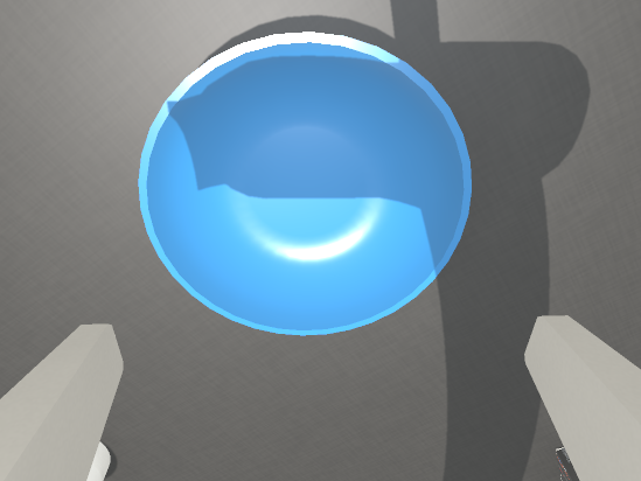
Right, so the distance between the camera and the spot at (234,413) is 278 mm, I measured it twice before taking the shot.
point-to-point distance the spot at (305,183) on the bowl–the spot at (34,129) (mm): 115
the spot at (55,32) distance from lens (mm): 167
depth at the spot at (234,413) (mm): 278
